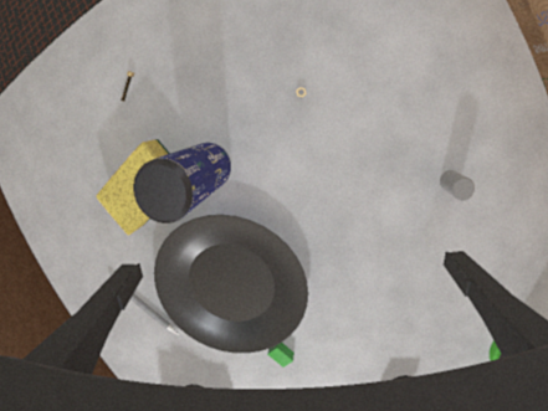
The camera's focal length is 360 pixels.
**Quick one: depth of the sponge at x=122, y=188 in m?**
~0.382 m

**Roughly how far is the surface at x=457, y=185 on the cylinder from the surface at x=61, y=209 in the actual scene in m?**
~0.495 m

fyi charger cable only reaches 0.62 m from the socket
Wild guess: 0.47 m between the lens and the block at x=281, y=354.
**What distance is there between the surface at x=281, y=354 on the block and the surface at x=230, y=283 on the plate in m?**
~0.113 m

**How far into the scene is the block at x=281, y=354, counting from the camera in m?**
~0.438 m

